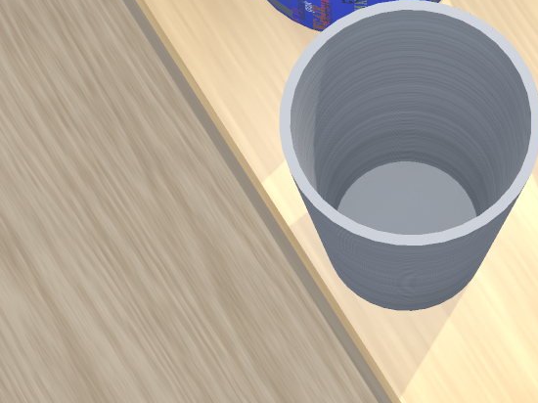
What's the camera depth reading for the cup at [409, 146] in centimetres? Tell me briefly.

In camera coordinates, the cup at [409, 146] has a depth of 73.9 cm.

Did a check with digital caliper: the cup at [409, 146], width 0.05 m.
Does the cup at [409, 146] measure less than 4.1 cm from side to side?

no

